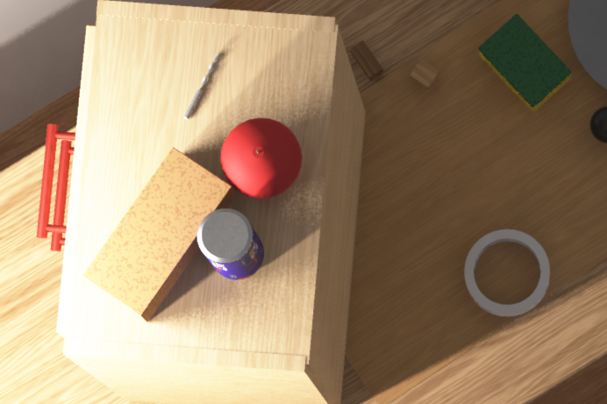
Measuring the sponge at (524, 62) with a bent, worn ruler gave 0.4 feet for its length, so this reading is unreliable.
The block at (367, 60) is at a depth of 12.8 feet.
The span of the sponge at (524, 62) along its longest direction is 0.3 feet.
